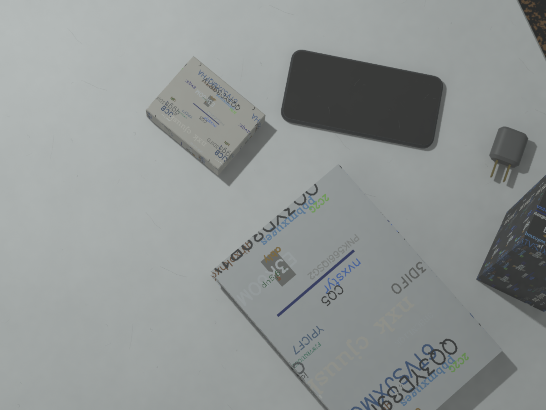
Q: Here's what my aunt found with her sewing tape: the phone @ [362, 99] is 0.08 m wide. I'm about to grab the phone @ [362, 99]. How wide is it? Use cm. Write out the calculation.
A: Physical size ≈ 8.0 cm (your figure)
There's nothing to calculate: the width is 8.0 cm.
